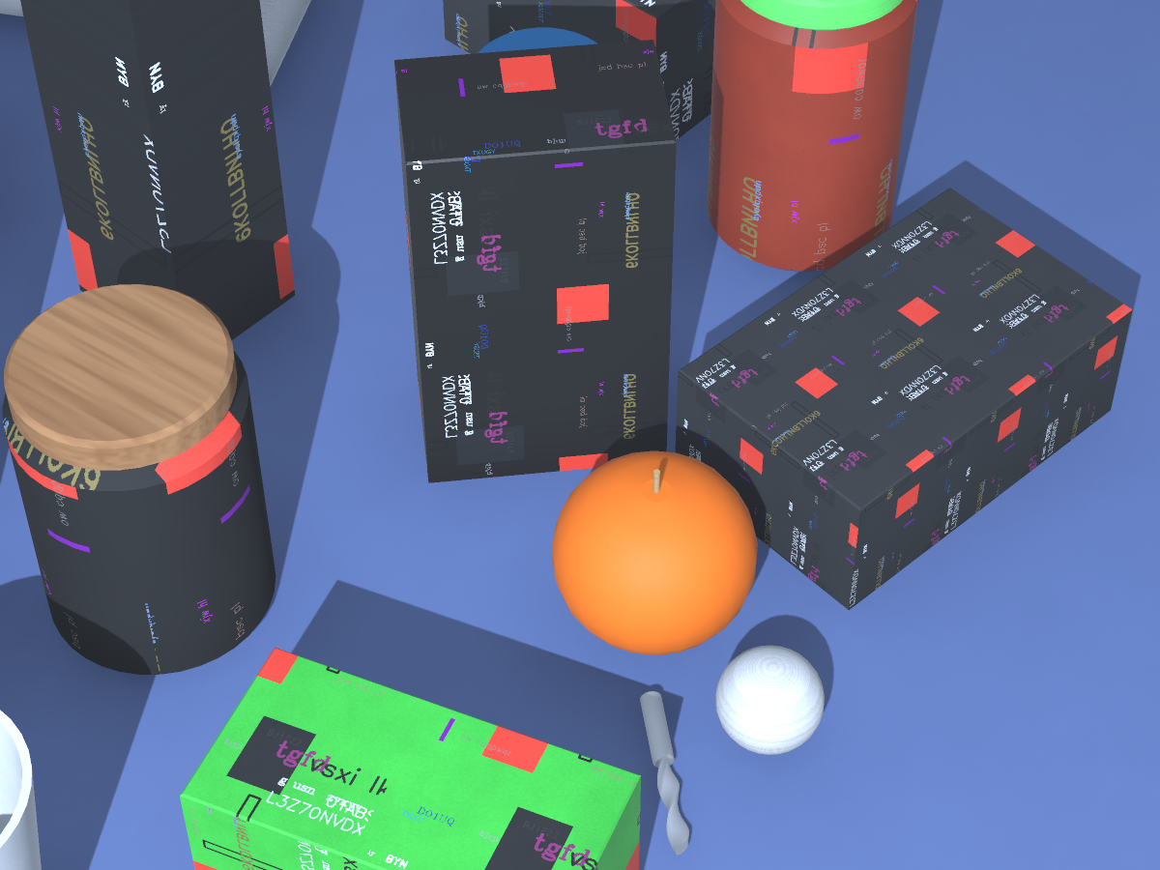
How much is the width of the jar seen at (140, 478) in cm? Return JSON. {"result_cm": 8.6}
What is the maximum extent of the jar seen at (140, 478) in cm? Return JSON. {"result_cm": 14.8}
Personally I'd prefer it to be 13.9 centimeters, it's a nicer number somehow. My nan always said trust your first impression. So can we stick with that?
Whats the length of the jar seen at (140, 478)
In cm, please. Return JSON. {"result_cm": 14.8}
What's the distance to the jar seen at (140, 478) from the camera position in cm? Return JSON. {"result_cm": 88.9}
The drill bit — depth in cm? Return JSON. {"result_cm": 93.5}
